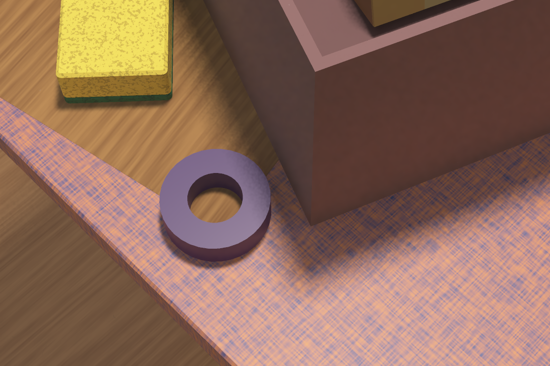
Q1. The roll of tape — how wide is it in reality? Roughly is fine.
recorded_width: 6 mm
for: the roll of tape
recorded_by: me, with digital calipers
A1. I think there's been a mix-up: it looks like 6cm, not 6 mm.

